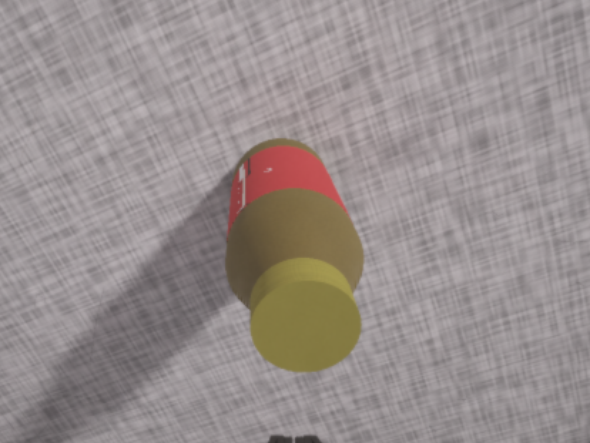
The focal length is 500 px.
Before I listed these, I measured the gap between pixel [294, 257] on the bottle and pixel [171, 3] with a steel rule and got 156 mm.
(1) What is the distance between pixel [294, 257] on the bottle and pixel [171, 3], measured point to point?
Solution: 156 mm
